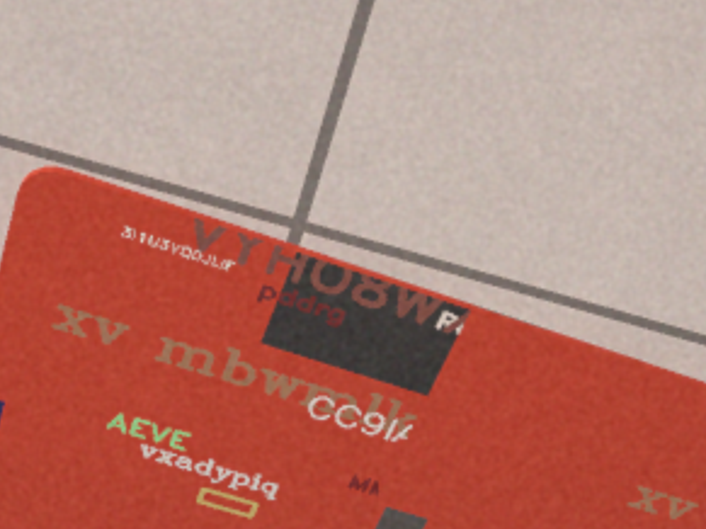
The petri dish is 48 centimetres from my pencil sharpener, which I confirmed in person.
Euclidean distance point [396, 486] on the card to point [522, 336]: 2.2 centimetres.
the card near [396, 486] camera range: 14.6 centimetres.
